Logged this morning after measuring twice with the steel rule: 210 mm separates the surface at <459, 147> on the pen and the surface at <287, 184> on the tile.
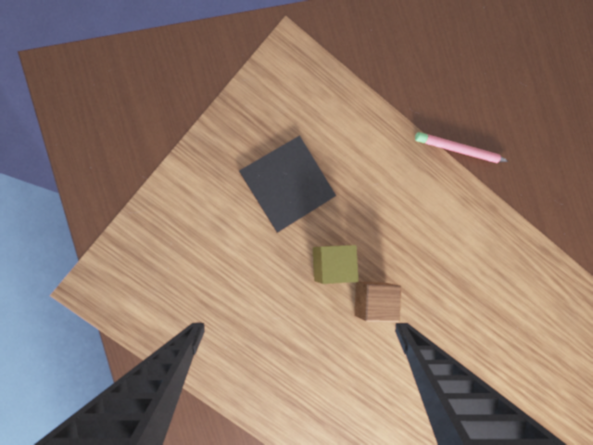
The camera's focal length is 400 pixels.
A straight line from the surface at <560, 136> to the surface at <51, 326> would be 919 mm long.
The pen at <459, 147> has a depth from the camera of 473 mm.
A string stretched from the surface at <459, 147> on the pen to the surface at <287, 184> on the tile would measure 210 mm.
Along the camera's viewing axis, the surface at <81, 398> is 826 mm out.
